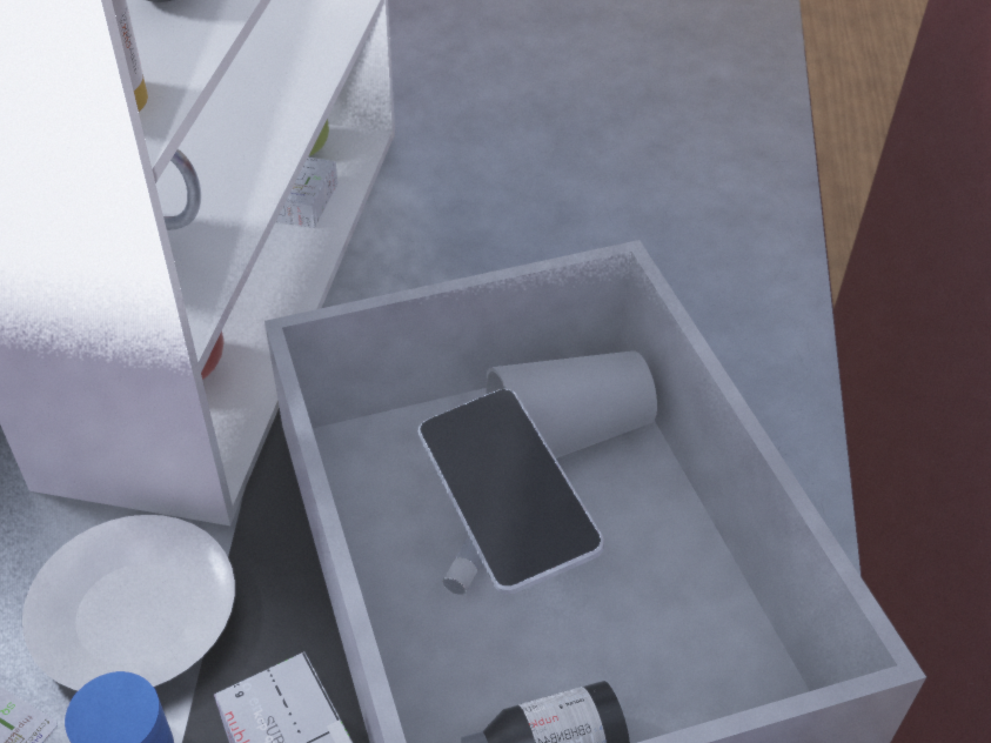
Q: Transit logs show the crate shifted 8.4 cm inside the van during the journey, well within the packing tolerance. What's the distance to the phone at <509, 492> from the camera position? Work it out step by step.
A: True size ≈ 7.7 cm
Opposite edges: (458, 515), (559, 464)
Apparent size = sqrt((559 - 458)^2 + (515 - 464)^2) = 113 px
Focal length ≈ 1170 px
Distance = focal length * true size / apparent size = 1170 * 7.7 / 113 = 79.7 cm
